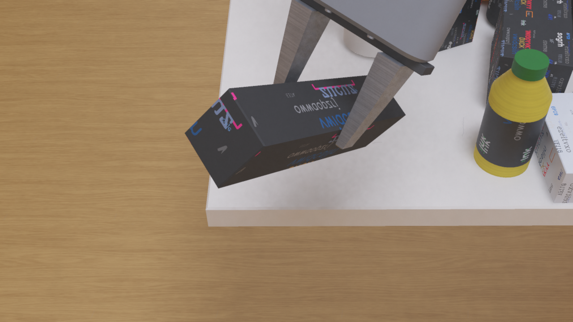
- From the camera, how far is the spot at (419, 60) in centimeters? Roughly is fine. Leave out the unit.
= 40
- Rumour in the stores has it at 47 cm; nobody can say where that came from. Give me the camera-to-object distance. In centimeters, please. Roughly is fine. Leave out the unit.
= 40
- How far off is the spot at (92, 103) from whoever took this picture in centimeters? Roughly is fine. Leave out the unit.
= 211
